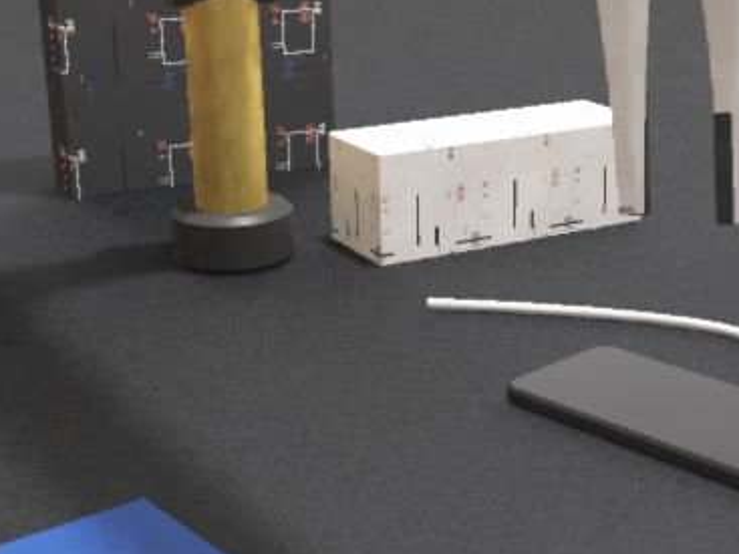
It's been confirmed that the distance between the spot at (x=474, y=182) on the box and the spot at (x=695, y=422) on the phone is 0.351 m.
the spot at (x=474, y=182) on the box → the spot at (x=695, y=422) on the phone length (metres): 0.351
